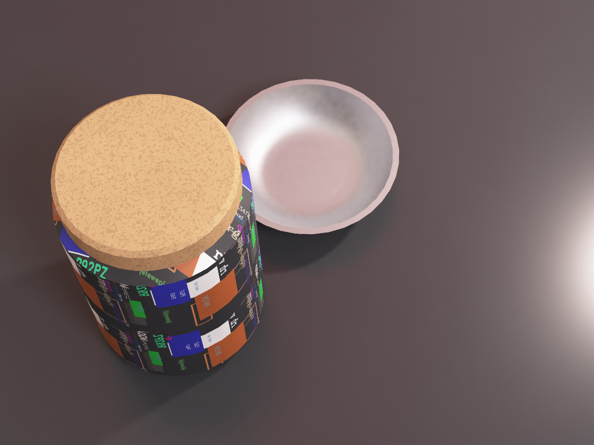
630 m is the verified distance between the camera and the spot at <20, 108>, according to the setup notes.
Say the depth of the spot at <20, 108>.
That 630 m doesn't fit this picture. I'd estimate 633 mm.
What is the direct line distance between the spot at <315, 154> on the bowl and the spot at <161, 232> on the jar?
approx 166 mm
